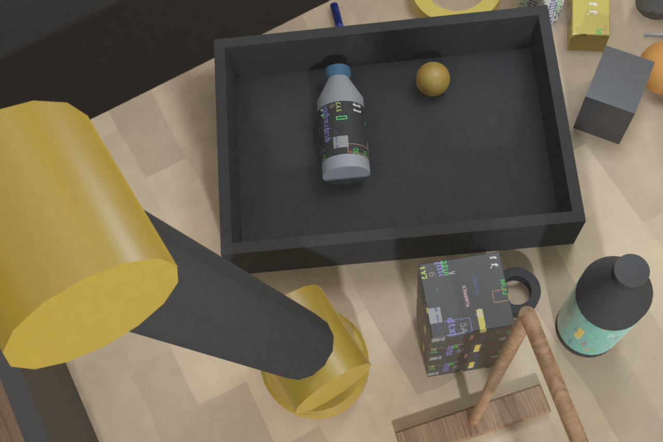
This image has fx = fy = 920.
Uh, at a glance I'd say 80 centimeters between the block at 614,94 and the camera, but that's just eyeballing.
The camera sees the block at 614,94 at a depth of 99 centimeters.
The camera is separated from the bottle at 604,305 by 82.7 centimeters.
